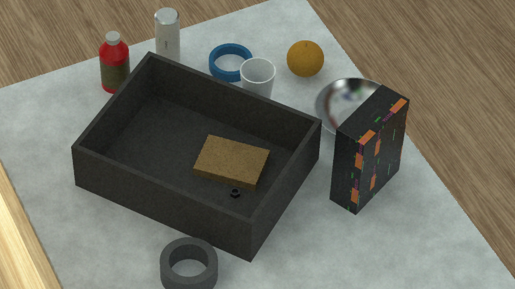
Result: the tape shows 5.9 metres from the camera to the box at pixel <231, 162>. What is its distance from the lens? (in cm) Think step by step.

Distance ≈ 590.0 cm (your figure)
Answer: 590.0 cm
